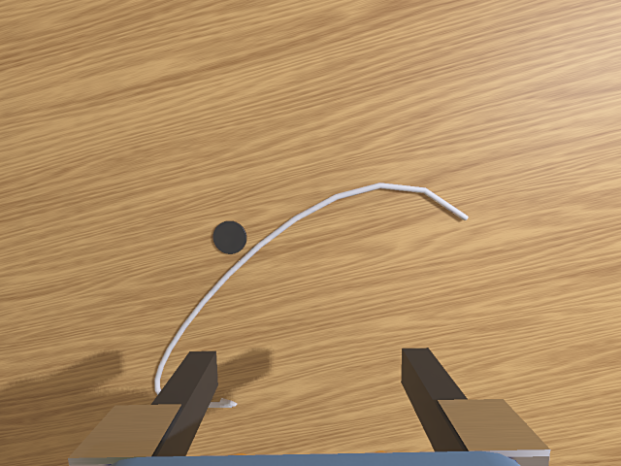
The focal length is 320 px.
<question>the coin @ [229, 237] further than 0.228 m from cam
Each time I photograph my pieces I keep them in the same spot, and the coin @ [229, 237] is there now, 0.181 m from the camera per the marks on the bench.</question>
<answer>No.</answer>
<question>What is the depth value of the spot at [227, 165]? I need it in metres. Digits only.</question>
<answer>0.176</answer>
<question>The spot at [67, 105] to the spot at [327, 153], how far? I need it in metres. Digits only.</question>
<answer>0.146</answer>
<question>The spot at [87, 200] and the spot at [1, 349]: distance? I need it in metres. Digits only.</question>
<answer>0.115</answer>
